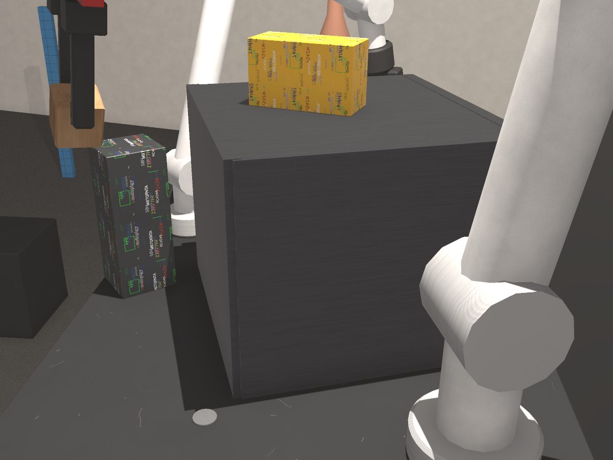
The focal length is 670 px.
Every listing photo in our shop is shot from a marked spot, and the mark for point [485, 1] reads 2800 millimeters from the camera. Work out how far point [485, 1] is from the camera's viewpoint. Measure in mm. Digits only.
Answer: 2800
